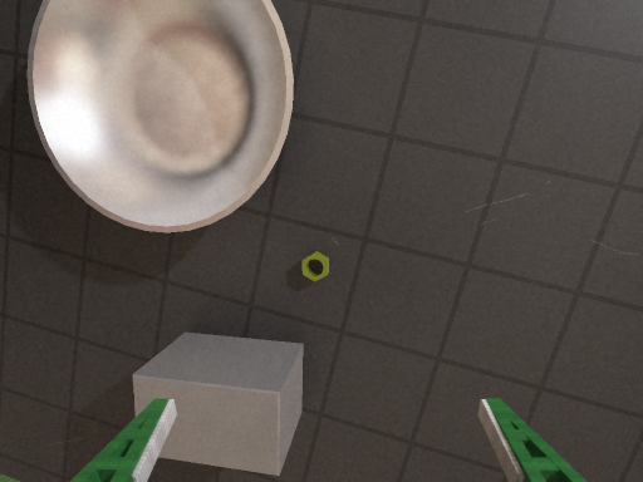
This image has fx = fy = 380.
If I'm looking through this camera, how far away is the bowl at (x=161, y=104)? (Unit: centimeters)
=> Depth: 19.4 cm.
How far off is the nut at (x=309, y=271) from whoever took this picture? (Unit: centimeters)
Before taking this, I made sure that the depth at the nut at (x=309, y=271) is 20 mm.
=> It looks closer to 19.7 cm, so I'd double-check that 20 mm.
